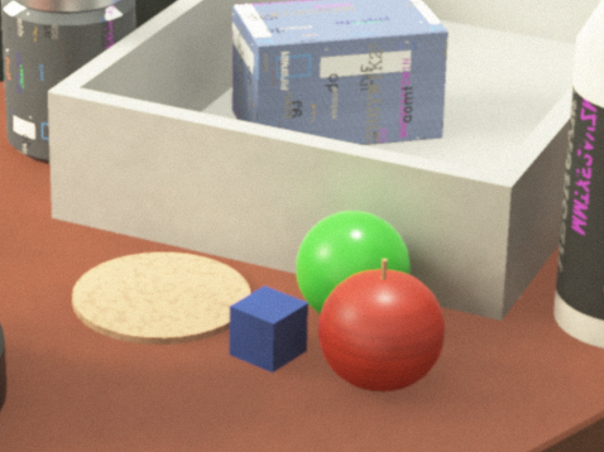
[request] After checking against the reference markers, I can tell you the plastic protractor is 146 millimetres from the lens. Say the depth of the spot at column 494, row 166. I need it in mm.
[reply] Depth: 1249 millimetres.
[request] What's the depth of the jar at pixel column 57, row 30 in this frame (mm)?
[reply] Roughly 1199 millimetres.
